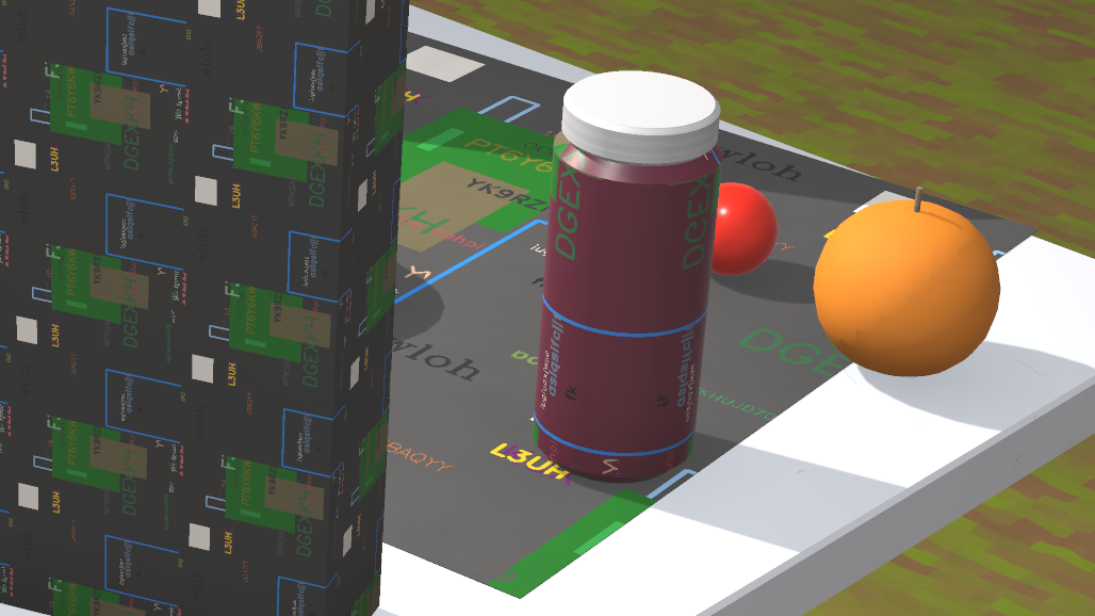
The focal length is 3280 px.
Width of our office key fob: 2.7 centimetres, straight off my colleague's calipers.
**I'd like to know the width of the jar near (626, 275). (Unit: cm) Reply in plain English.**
Measured across, the jar near (626, 275) comes to 6.1 centimetres.

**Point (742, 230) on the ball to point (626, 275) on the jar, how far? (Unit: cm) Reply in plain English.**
A straight line from point (742, 230) on the ball to point (626, 275) on the jar would be 19.9 centimetres long.

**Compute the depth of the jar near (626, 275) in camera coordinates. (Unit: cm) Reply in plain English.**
The range from the camera to the jar near (626, 275) is 119.6 centimetres.

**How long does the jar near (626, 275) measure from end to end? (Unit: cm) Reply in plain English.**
The overall length of the jar near (626, 275) works out to 15.4 centimetres.

